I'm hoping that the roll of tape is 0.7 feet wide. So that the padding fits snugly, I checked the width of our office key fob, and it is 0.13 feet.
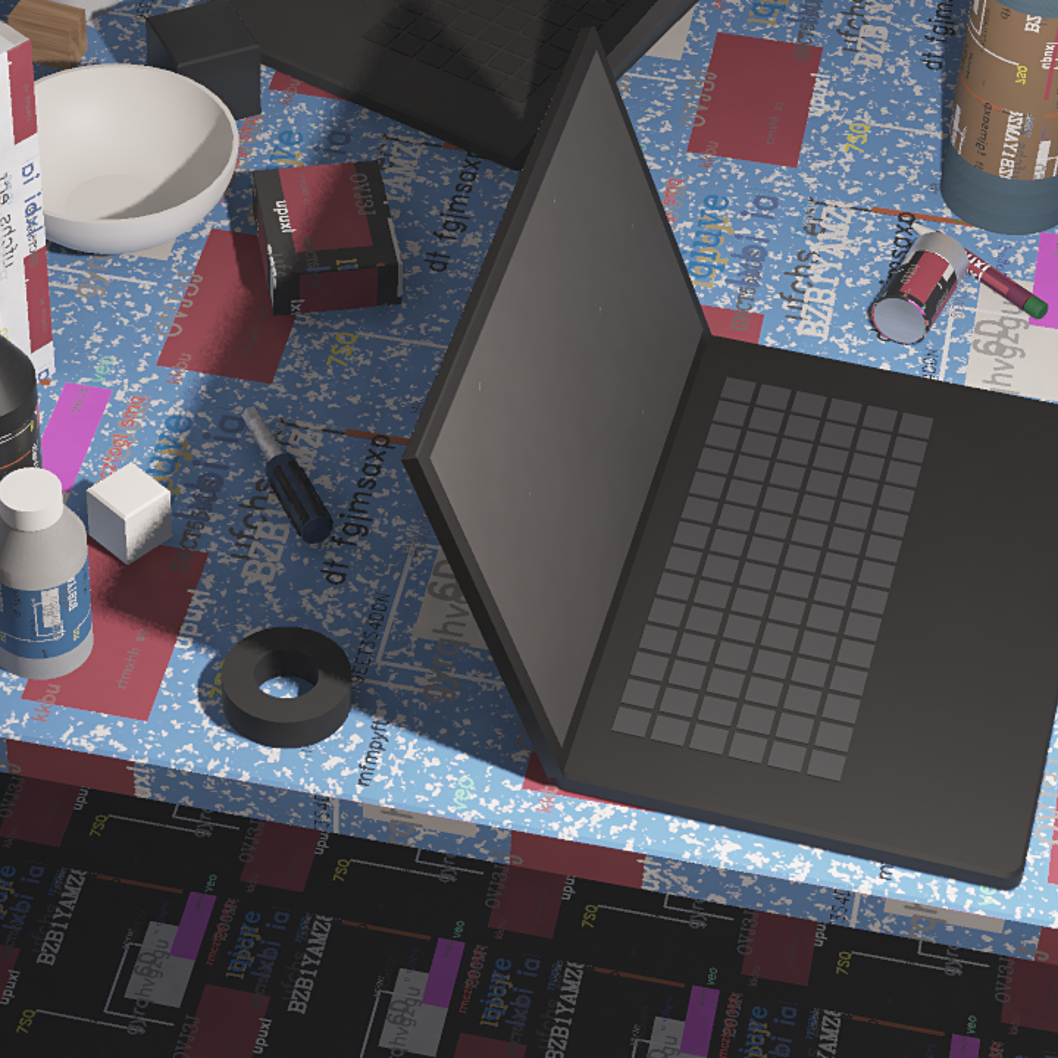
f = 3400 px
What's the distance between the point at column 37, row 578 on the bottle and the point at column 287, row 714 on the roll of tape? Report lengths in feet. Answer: 0.4 feet.
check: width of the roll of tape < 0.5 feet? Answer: Yes.
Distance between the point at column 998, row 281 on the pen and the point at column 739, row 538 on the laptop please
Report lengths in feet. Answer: 0.9 feet.
